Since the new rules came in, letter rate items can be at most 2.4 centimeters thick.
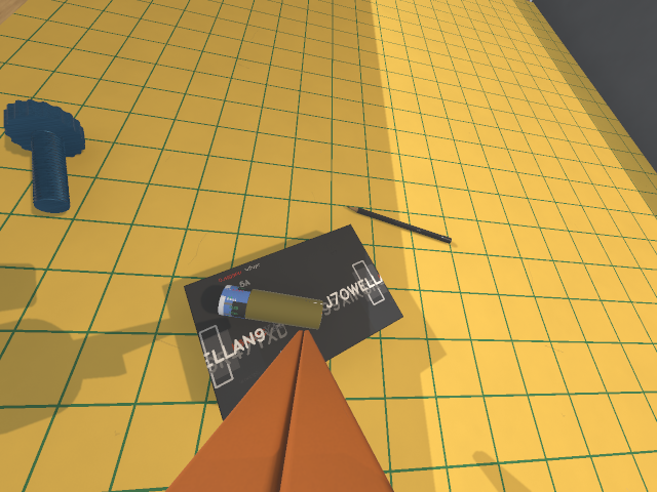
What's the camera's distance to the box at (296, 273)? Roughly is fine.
19 centimeters

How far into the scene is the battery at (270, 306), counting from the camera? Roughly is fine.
16 centimeters

